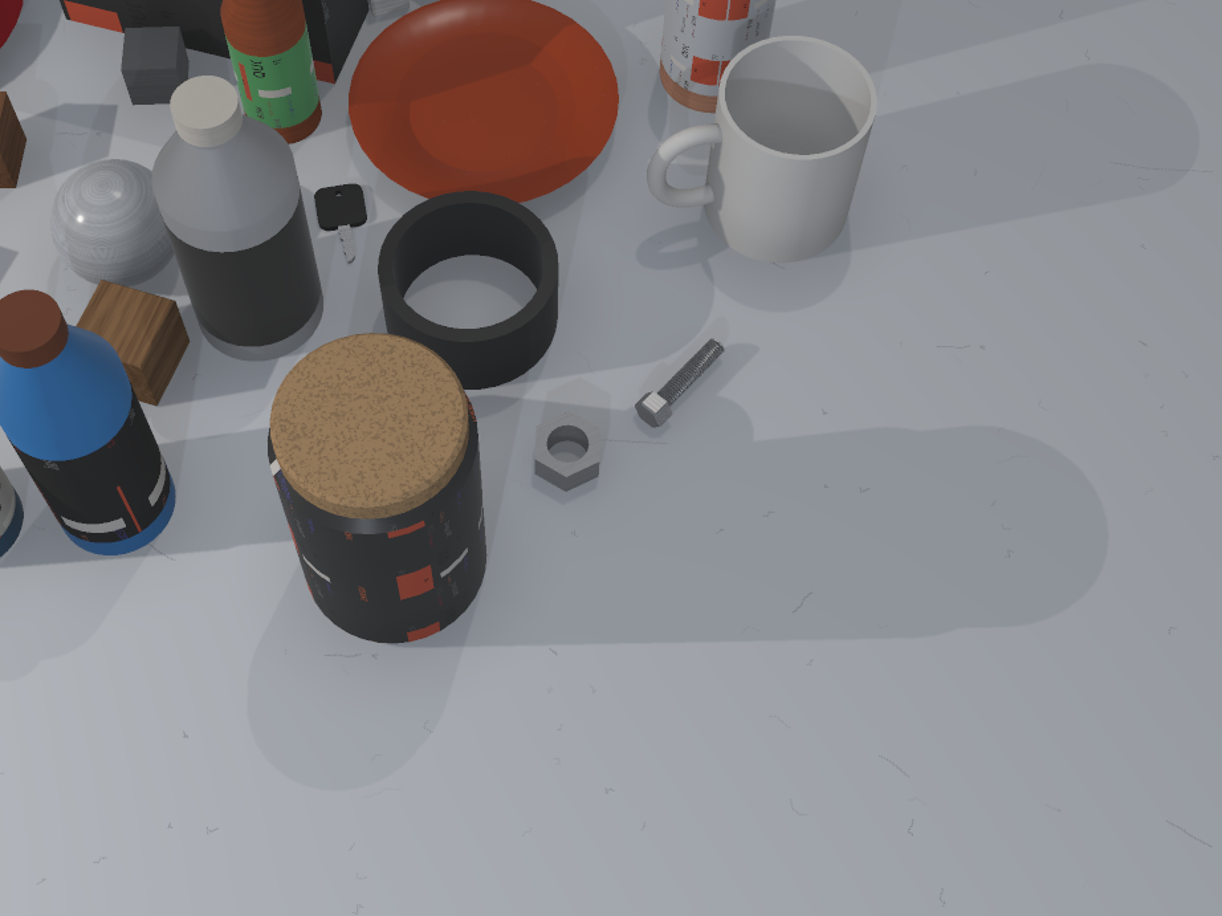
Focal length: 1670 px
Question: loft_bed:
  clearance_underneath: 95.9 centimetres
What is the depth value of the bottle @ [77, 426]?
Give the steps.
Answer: True size: about 5.6 cm
Edge pixels: (16, 450), (135, 391)
Size in pixels = sqrt((135 - 16)^2 + (450 - 391)^2) = 133 px
Distance from the camera = focal length * true size / size in pixels = 1670 * 5.6 / 133 = 70.3 cm
